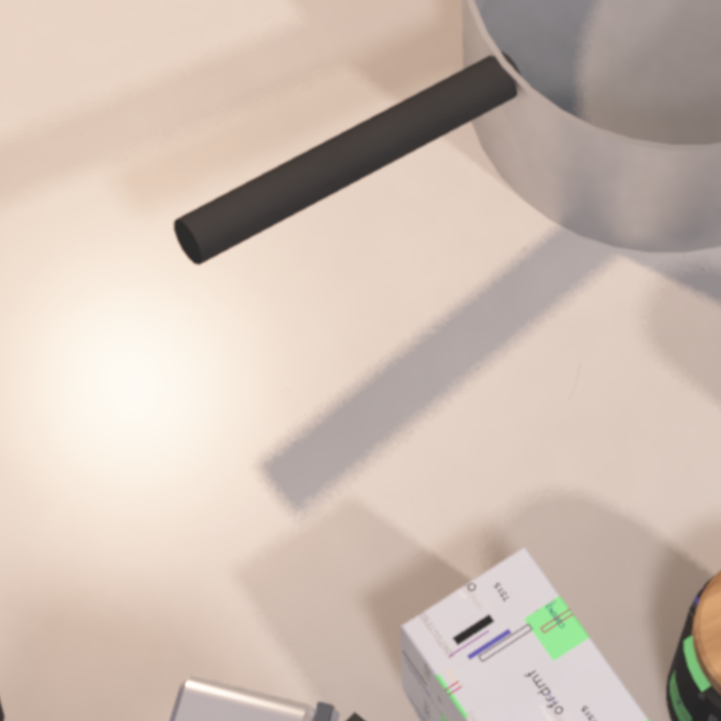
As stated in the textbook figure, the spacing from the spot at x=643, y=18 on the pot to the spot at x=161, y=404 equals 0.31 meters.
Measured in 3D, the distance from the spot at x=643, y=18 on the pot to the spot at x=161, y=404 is 0.31 meters.
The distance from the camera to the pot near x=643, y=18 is 1.346 meters.
